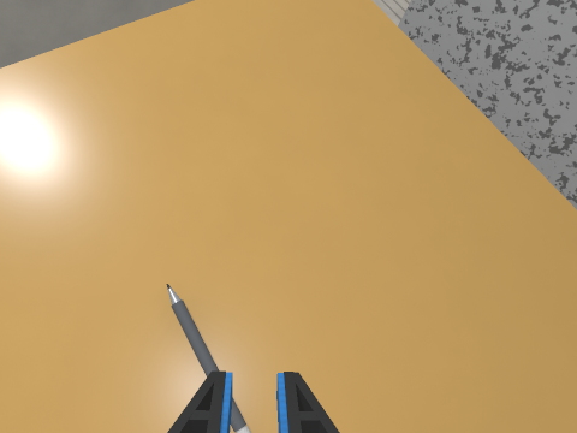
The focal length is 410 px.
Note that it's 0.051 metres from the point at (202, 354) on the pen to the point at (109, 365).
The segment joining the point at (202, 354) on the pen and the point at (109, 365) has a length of 0.051 metres.
